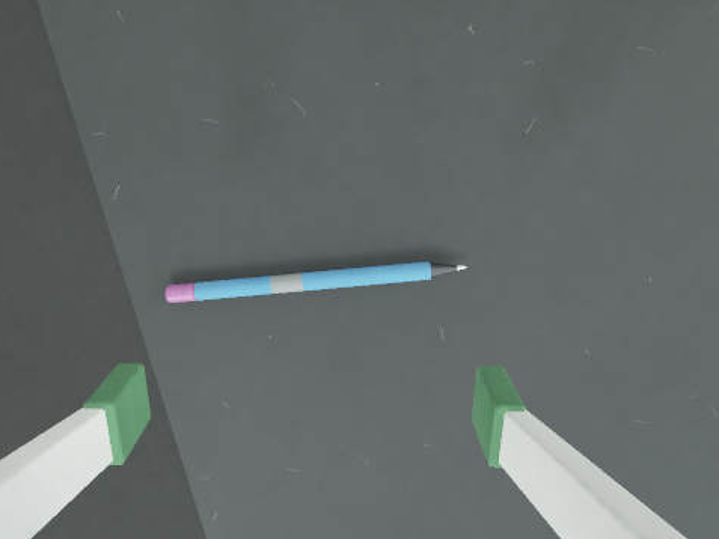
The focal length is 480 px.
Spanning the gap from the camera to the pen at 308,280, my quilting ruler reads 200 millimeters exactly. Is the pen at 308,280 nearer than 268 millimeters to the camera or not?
Yes
